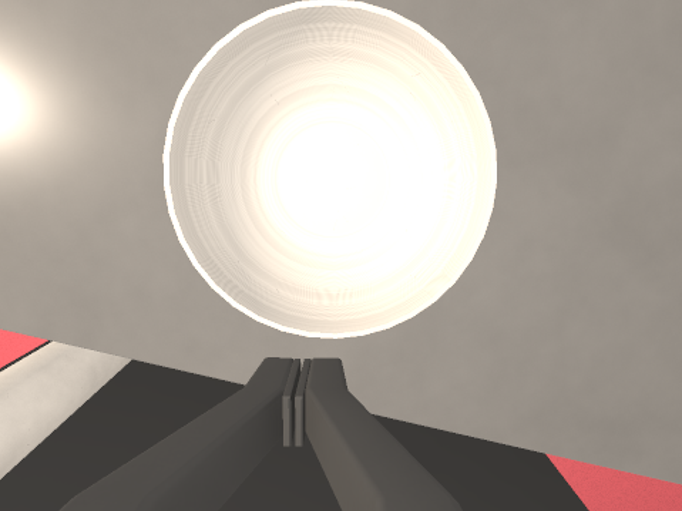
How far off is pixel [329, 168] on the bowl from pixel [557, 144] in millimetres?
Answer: Roughly 154 mm
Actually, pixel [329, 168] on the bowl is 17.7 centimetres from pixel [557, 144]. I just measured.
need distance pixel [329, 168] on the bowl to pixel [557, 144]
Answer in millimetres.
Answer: 177 mm
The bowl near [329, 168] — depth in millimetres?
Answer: Roughly 287 mm
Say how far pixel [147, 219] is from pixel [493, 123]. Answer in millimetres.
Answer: Roughly 275 mm
